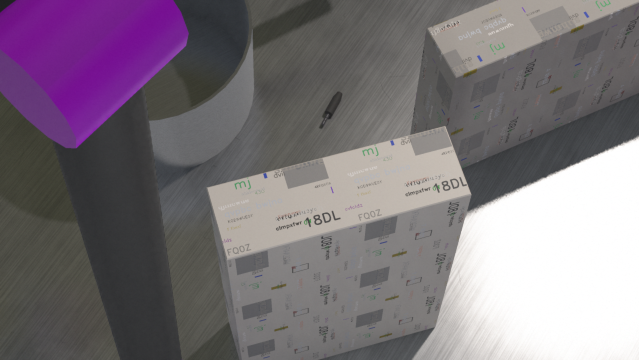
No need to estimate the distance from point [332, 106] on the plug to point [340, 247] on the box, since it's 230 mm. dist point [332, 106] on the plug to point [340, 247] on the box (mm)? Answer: 230 millimeters
